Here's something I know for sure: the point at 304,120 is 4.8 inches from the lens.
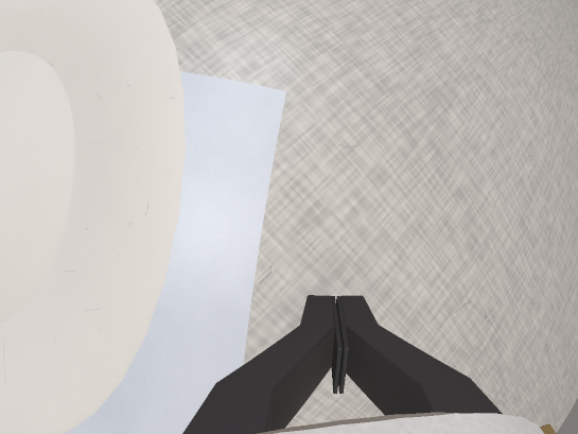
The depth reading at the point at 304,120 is 4.8 inches.
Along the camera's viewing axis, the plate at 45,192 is 3.7 inches out.
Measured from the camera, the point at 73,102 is 3.8 inches away.
